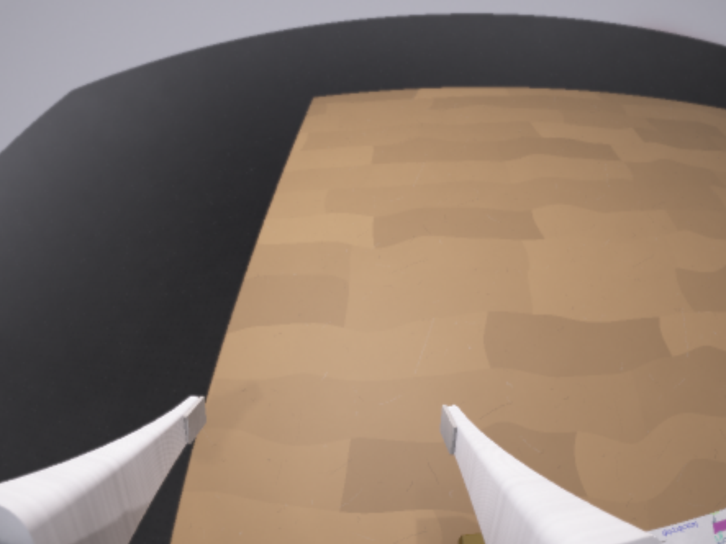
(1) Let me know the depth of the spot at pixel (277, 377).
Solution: 319 mm
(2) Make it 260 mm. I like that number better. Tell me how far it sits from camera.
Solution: 319 mm
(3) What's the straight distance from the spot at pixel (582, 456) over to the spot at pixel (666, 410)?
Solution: 82 mm
